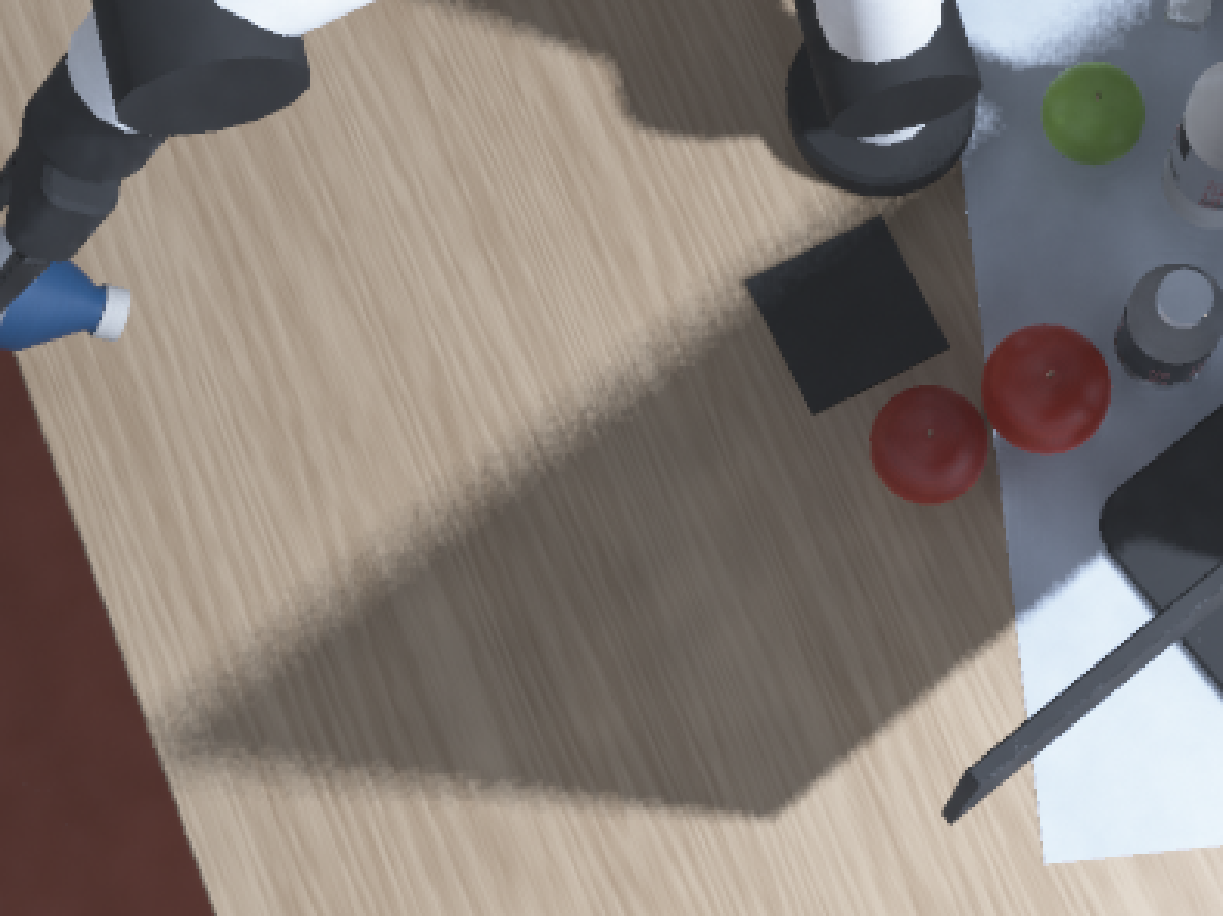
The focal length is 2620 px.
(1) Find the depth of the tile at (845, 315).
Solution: About 5 ft
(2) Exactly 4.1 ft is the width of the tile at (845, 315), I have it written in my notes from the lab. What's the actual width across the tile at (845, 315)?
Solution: I think there's been a mix-up: it looks like 0.3 ft, not 4.1 ft.
